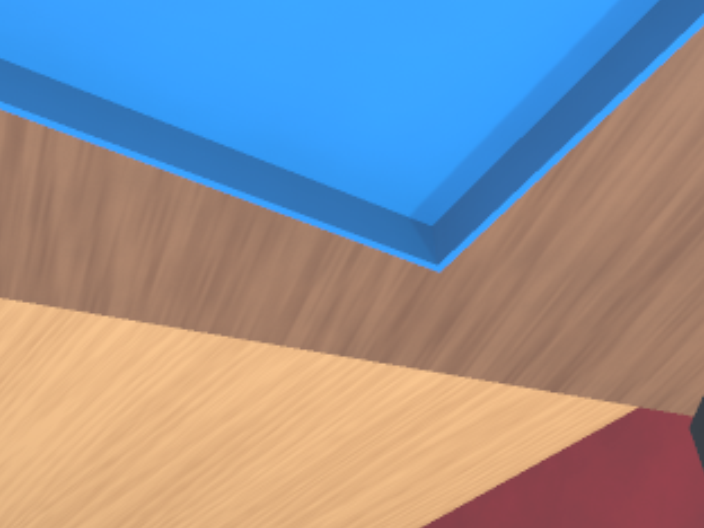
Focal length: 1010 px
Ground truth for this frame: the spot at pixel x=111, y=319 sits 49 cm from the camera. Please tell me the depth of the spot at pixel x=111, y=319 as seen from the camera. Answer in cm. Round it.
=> 49 cm
